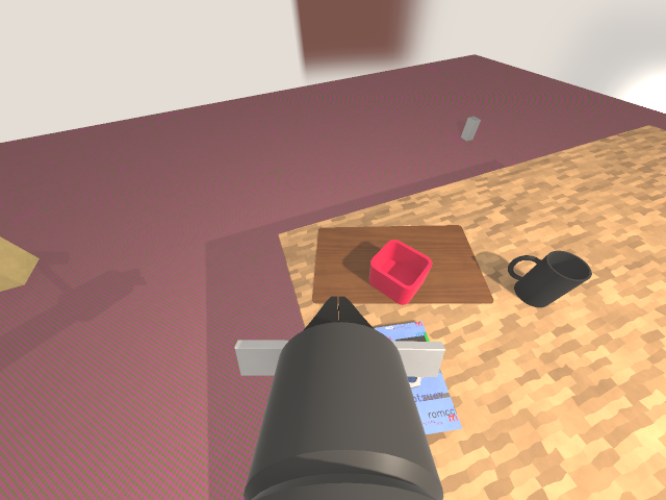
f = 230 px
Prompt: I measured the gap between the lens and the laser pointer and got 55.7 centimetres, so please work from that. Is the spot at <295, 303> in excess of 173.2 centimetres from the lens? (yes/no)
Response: no

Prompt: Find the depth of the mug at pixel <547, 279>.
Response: 42.5 centimetres

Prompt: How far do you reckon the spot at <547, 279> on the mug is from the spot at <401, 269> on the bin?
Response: 26.5 centimetres

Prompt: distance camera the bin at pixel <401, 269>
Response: 54.9 centimetres

